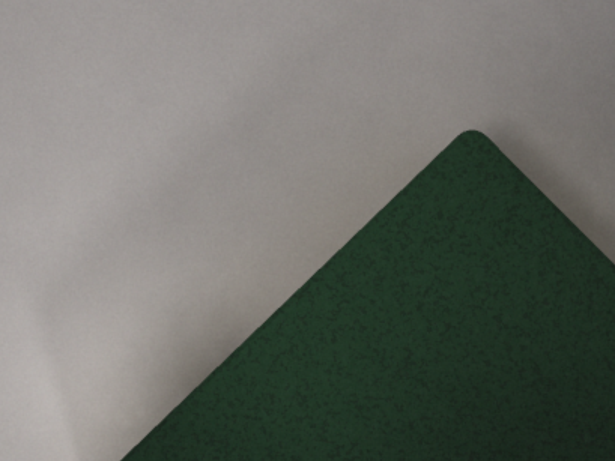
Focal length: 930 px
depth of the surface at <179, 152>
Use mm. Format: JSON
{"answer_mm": 210}
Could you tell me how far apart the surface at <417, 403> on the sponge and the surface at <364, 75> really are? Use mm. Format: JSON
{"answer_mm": 77}
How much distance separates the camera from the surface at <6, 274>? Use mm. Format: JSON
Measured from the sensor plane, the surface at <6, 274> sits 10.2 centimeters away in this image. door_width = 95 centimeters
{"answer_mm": 102}
